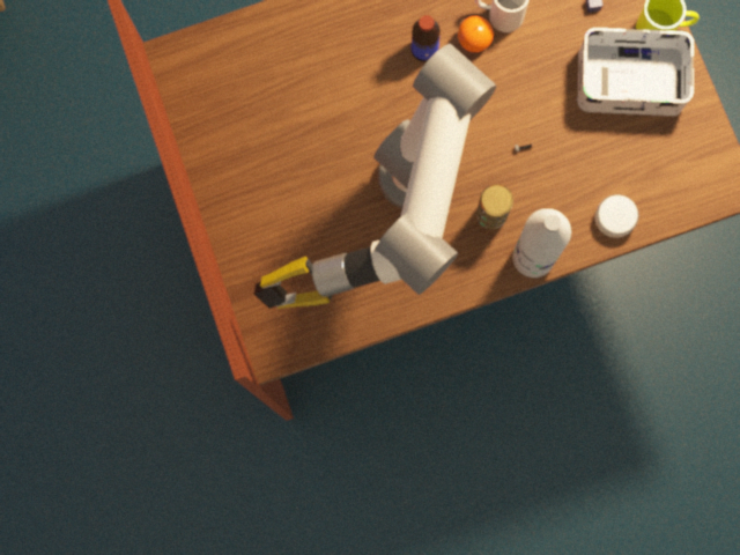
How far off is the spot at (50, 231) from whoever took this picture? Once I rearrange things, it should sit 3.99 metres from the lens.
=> about 3.43 metres
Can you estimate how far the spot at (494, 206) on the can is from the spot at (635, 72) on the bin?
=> about 0.47 metres
